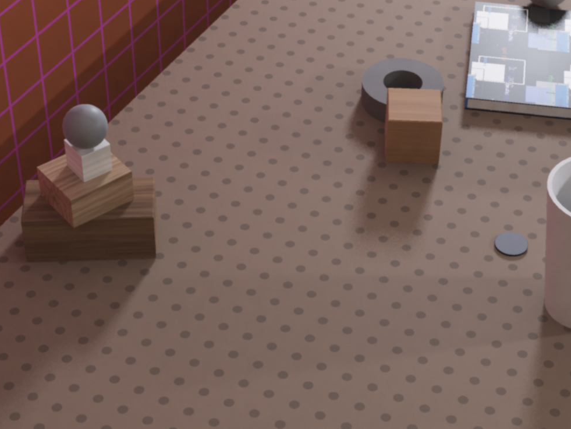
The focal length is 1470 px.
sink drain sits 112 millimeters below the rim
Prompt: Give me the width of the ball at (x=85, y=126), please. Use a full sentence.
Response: The physical width of the ball at (x=85, y=126) comes out to 30 millimeters.

